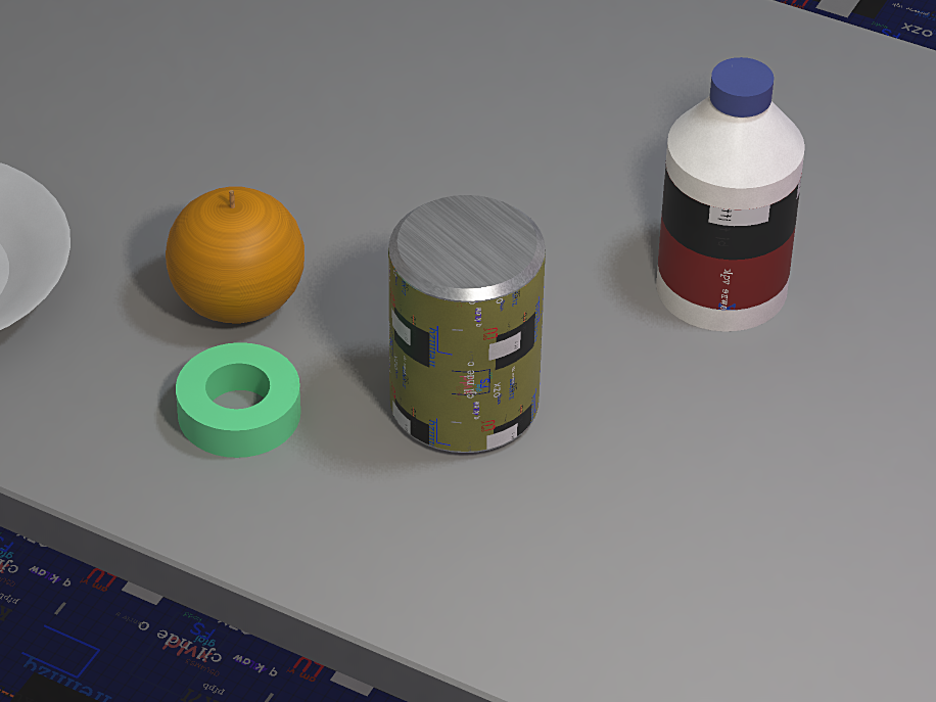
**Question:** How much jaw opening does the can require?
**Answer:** ~0.07 m.

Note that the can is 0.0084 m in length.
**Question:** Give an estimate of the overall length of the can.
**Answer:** About 0.13 m, going by the photo. Is 0.0084 m a typo?

